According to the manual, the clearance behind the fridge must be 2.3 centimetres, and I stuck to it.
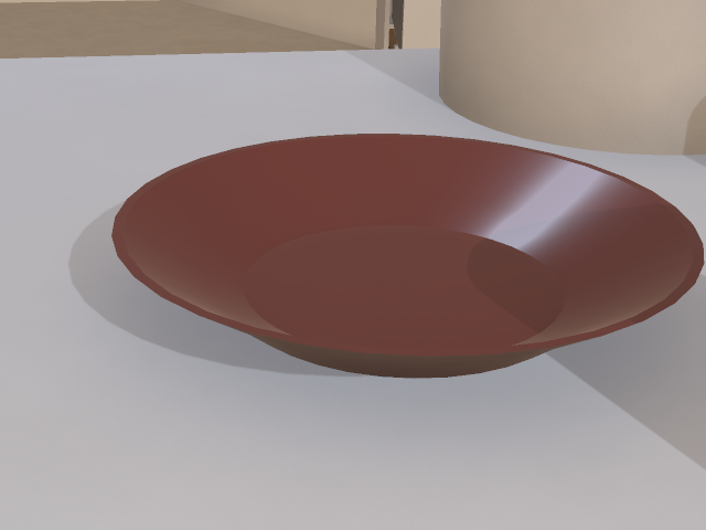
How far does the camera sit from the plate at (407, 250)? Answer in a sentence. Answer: The plate at (407, 250) sits 38.5 centimetres from the camera.
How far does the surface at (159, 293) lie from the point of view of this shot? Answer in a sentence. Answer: In camera coordinates, the surface at (159, 293) has a depth of 30.4 centimetres.
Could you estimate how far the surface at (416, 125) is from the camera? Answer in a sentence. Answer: The depth of the surface at (416, 125) is 52 centimetres.
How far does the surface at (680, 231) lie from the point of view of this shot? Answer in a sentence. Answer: The distance between the lens and the surface at (680, 231) is 35.3 centimetres.
